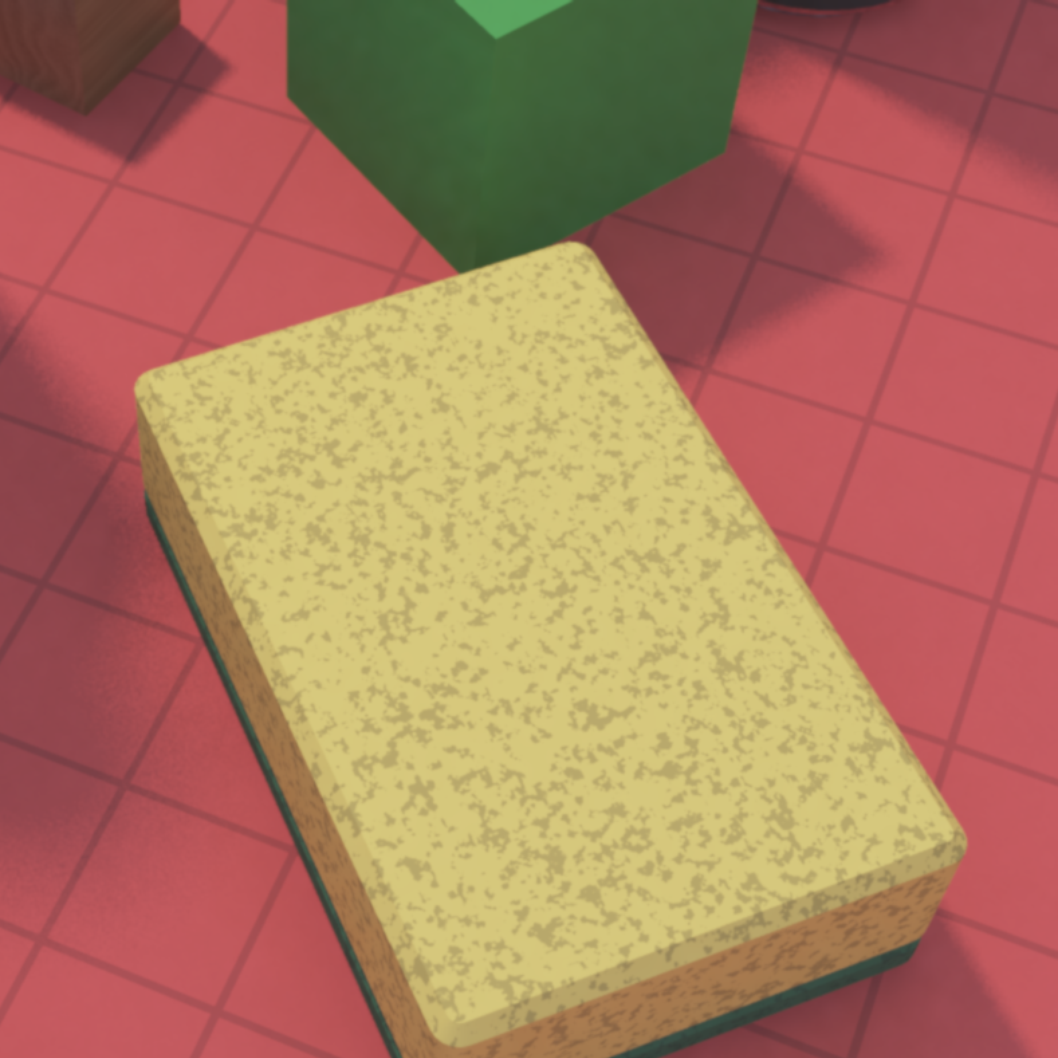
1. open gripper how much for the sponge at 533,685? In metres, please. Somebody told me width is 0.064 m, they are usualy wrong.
0.072
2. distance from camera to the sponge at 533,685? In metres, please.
0.282
